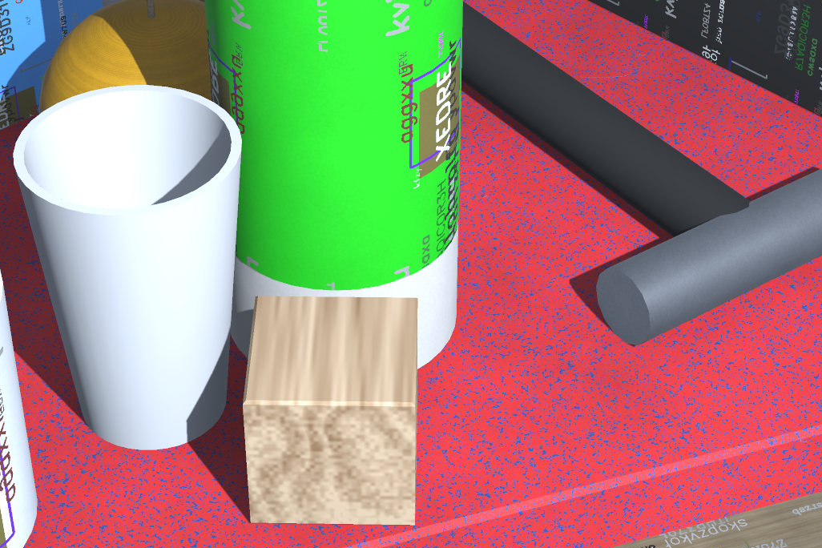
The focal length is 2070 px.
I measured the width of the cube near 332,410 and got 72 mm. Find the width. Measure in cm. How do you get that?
Physical size = 7.2 cm (your figure)
So the width is 7.2 cm.
